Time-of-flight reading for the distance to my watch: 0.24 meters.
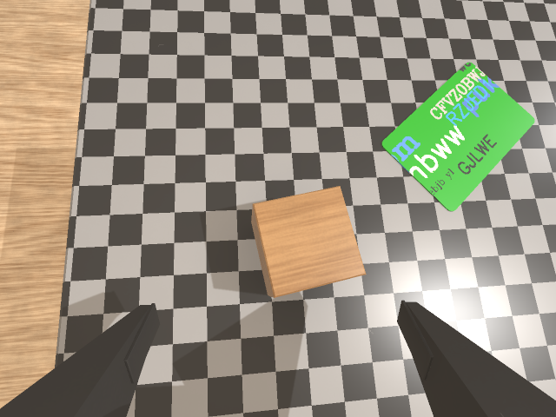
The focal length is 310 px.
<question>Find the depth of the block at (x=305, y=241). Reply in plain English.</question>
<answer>The camera sees the block at (x=305, y=241) at a depth of 0.12 meters.</answer>
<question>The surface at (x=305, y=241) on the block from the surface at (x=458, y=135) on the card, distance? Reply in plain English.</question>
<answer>Straight-line distance, the surface at (x=305, y=241) on the block to the surface at (x=458, y=135) on the card: 0.124 meters.</answer>
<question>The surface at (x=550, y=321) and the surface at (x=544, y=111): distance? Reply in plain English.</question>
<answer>A straight line from the surface at (x=550, y=321) to the surface at (x=544, y=111) would be 0.124 meters long.</answer>
